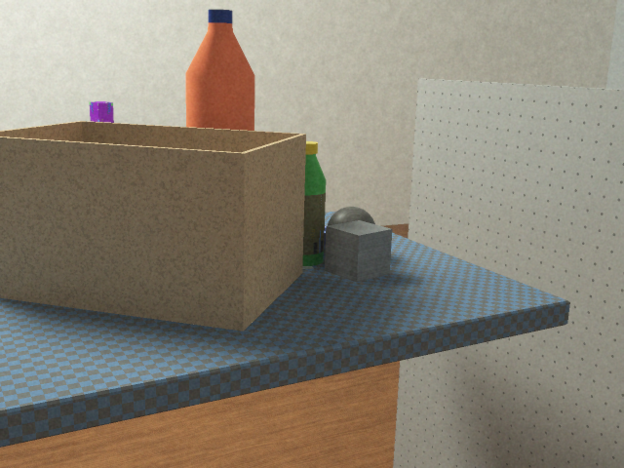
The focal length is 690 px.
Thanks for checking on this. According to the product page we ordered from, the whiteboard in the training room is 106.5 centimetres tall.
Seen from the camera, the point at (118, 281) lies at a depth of 68.5 centimetres.
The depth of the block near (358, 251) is 81 centimetres.
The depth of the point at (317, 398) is 244.6 centimetres.
